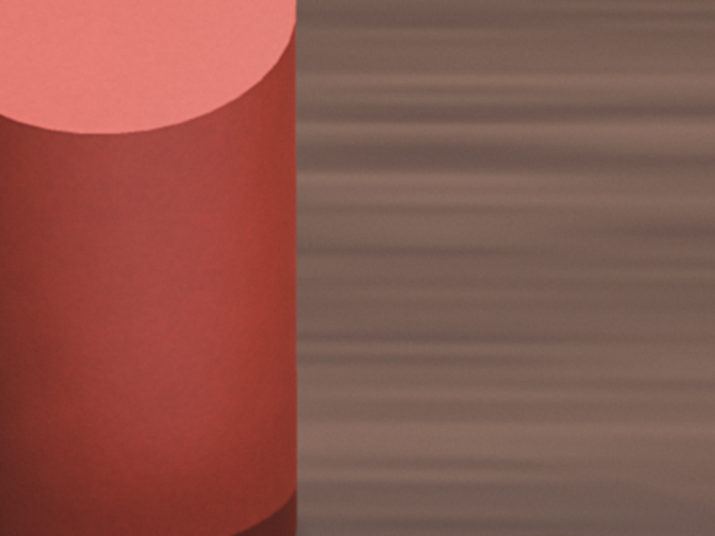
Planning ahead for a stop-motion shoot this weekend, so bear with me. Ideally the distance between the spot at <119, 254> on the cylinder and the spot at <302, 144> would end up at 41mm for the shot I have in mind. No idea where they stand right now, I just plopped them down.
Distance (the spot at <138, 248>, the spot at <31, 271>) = 10mm
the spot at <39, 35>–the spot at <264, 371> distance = 40mm
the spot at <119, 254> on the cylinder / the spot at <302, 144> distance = 89mm
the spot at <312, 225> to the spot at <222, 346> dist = 67mm
